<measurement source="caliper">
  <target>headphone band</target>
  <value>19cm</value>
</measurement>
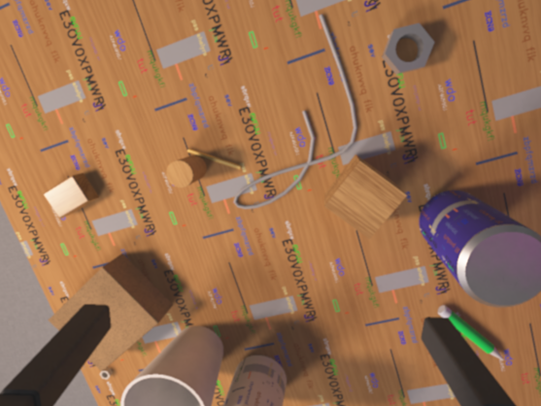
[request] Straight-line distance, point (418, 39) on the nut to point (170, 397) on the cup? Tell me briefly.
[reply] roughly 47cm
